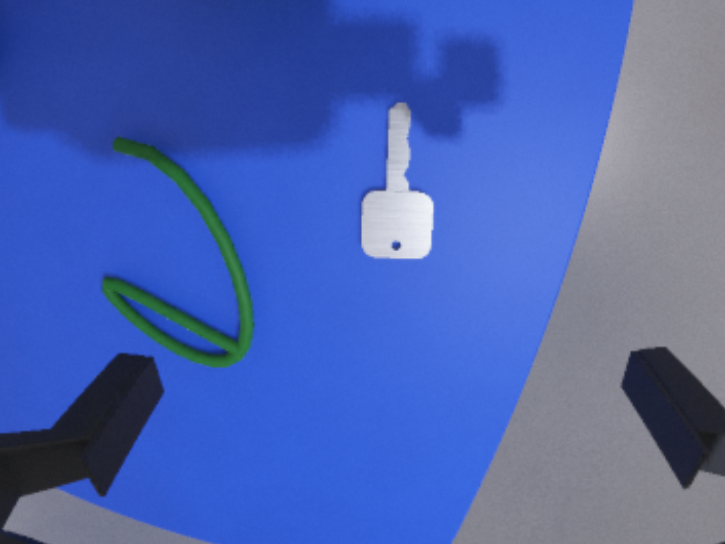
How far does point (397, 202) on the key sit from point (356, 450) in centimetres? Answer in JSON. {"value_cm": 13.2}
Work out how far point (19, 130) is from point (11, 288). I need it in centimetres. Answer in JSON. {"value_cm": 8.9}
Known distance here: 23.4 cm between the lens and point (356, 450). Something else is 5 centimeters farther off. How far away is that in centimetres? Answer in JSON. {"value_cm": 28.4}
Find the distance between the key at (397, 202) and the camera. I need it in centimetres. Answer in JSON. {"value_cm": 17.6}
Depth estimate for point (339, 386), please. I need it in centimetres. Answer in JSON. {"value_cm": 21.7}
